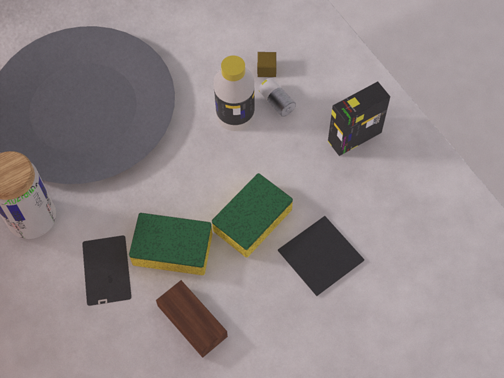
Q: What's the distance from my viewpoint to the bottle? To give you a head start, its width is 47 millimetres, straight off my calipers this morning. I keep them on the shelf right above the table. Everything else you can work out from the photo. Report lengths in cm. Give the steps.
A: True size = 4.7 cm (your figure)
Edges: (214, 93), (254, 93)
Apparent size = 254 - 214 = 40 px
Focal length ≈ 840 px
Distance = focal length * true size / apparent size = 840 * 4.7 / 40 = 98.7 cm
